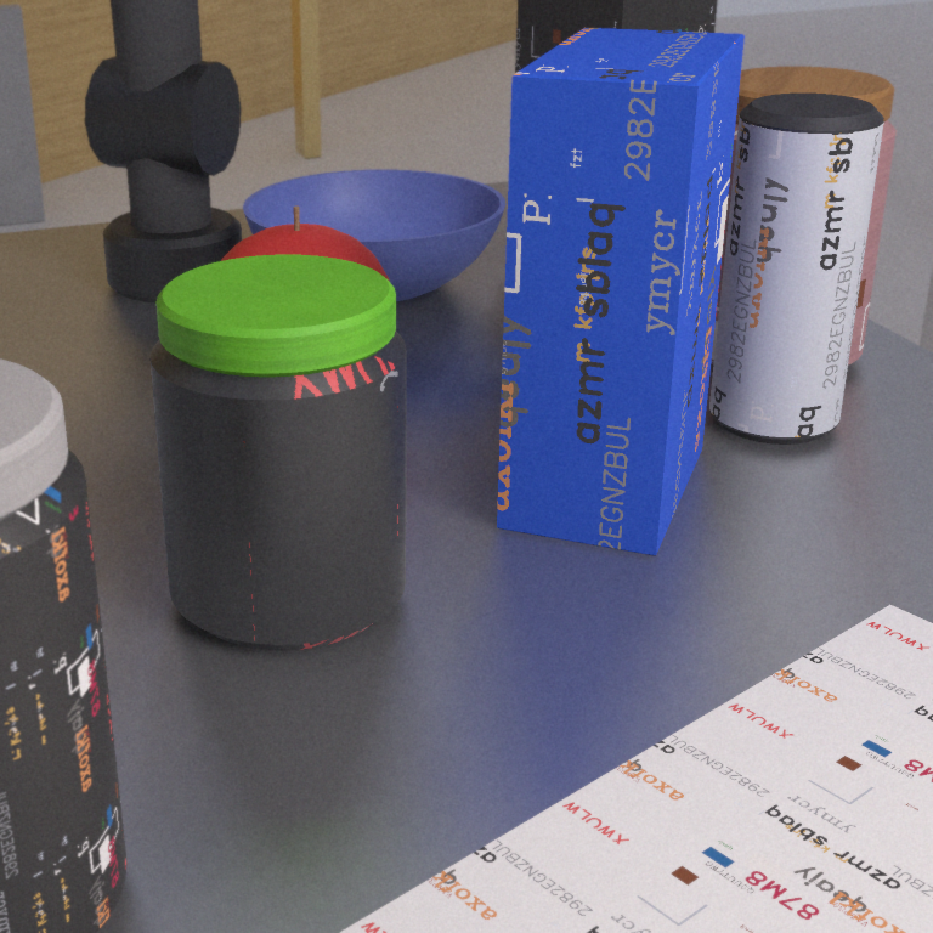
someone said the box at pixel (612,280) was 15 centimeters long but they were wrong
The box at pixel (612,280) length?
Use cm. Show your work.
Depth ≈ 51.5 cm
Edge pixels: (578, 541), (631, 29)
Size in the image = √((631 - 578)² + (541 - 29)²) = 515 px
Focal length ≈ 1430 px
True size = depth · size in the image / focal length = 51.5 · 515 / 1430 = 18.5 cm
